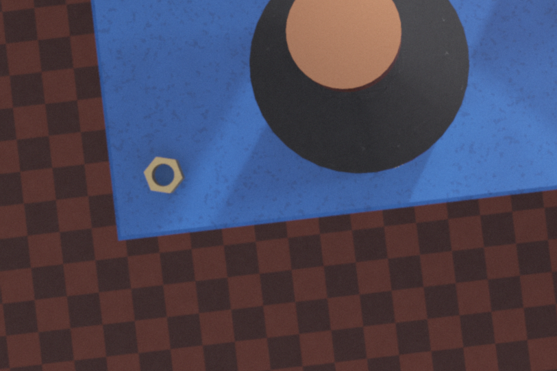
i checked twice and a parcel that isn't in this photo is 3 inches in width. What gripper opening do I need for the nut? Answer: 0.8 inches
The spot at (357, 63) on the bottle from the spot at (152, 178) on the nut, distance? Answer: 12.4 inches
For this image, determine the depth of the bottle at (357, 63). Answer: 13.9 inches
